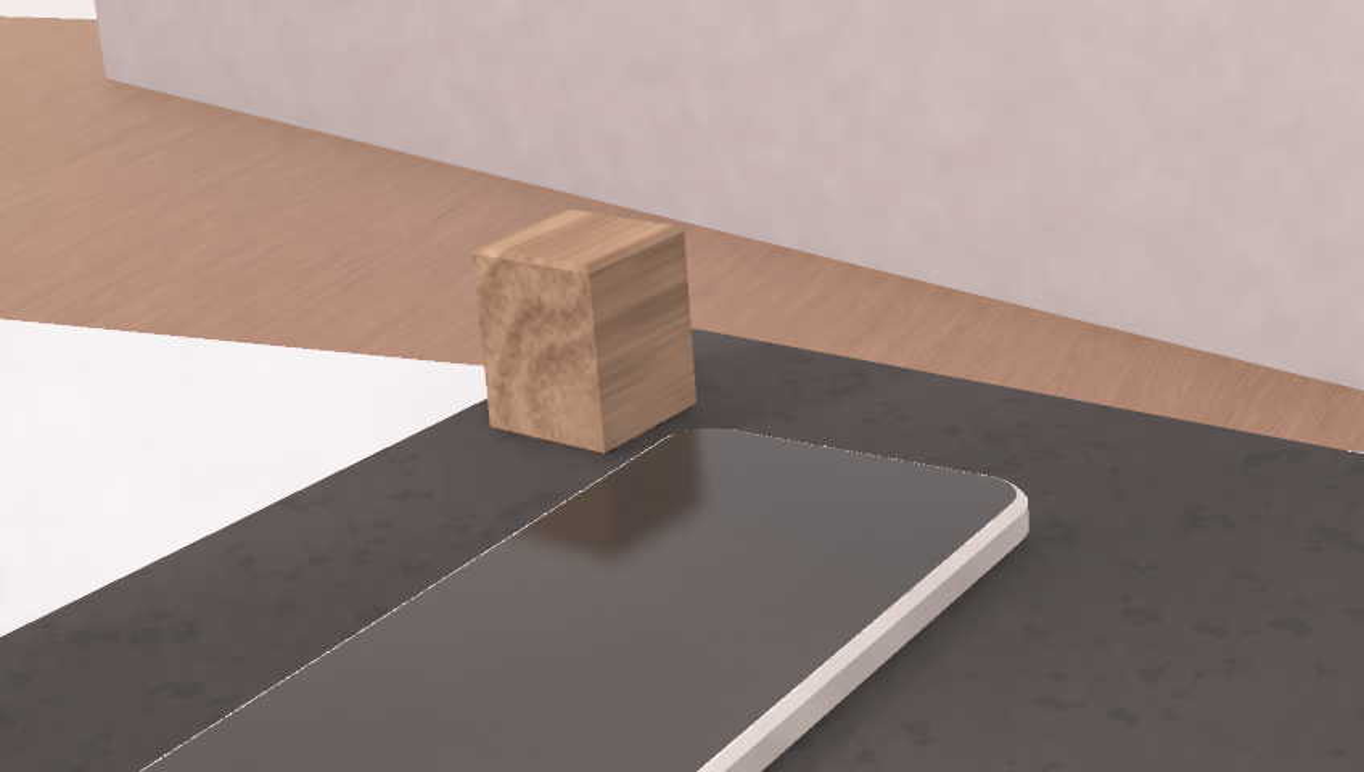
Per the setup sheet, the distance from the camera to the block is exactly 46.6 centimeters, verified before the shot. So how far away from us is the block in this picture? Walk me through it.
Depth = 46.6 cm (given)
No estimate is needed, so the answer is 46.6 cm.
